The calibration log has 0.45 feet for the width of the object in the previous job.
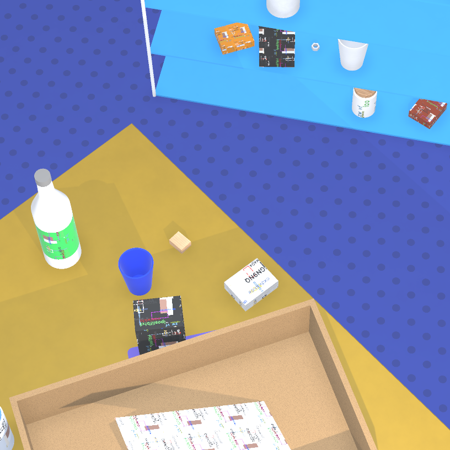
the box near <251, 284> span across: 0.3 feet.
